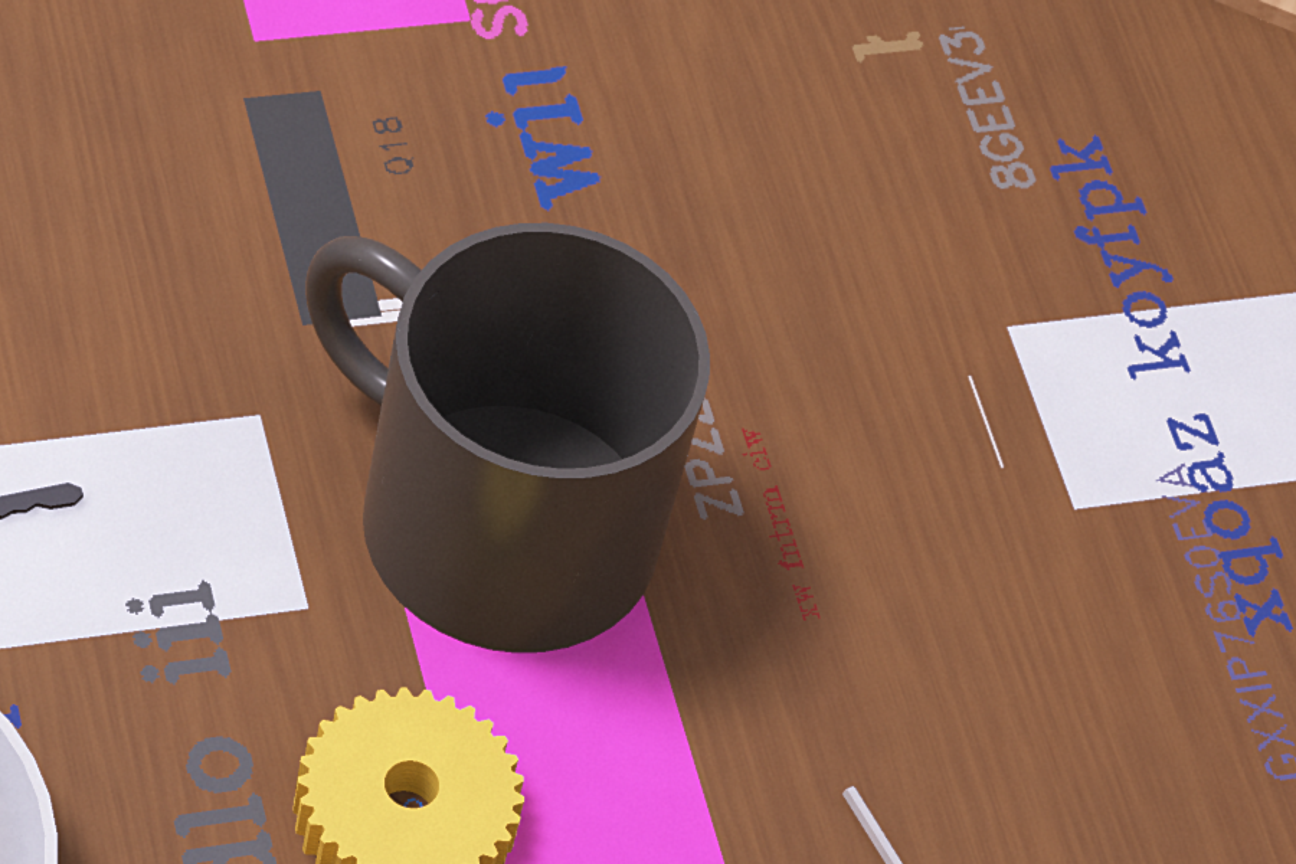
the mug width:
89 millimetres
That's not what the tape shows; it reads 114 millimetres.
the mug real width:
114 millimetres
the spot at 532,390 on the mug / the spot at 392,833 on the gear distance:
194 millimetres
